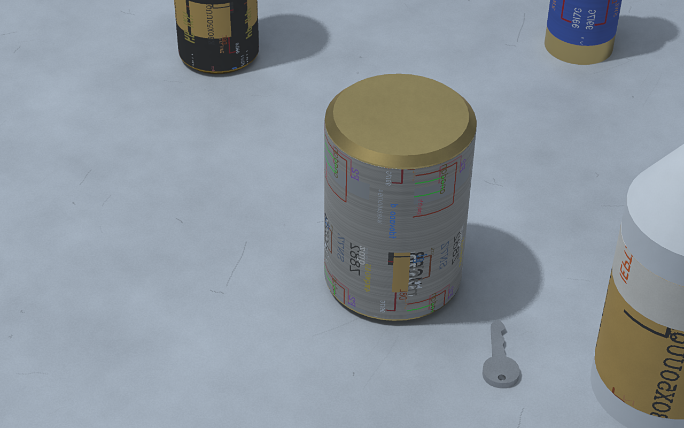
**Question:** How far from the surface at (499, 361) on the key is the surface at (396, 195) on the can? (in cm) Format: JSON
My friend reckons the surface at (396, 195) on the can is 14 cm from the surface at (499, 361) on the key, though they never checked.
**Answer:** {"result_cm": 10.5}

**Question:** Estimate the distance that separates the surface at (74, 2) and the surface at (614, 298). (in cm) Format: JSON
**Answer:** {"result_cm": 47.6}

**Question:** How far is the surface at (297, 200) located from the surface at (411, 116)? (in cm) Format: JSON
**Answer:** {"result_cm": 14.1}

